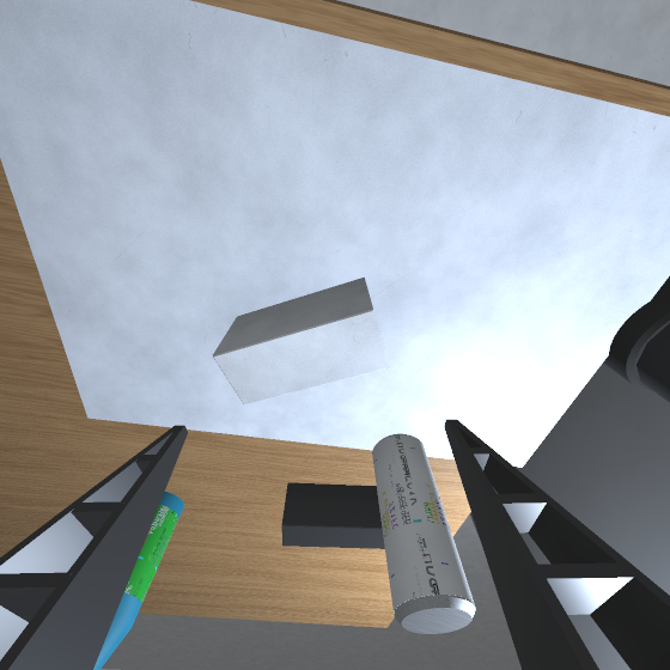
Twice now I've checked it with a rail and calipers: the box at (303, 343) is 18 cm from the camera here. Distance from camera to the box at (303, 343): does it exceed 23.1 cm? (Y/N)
N.
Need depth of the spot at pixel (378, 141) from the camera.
17.6 cm.
